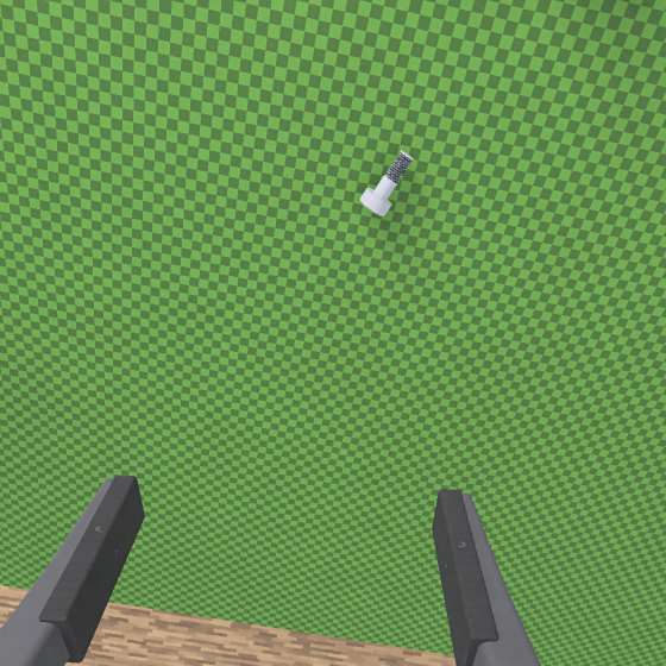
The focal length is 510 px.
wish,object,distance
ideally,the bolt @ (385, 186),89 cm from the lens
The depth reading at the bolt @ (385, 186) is 38 cm.
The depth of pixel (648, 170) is 38 cm.
